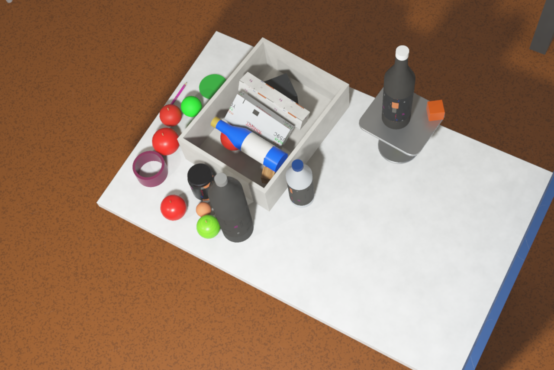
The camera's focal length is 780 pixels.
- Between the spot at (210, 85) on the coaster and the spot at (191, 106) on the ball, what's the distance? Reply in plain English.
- The 3D distance between the spot at (210, 85) on the coaster and the spot at (191, 106) on the ball comes to 0.12 m.
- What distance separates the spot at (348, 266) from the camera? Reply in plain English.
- The range from the camera to the spot at (348, 266) is 2.07 m.
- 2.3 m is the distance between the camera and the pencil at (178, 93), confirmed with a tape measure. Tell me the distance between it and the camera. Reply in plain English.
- The camera depth at the pencil at (178, 93) is 2.3 m.
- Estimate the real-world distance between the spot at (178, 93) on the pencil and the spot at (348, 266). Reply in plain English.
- In the real scene, the spot at (178, 93) on the pencil and the spot at (348, 266) are separated by 0.73 m, point to point.
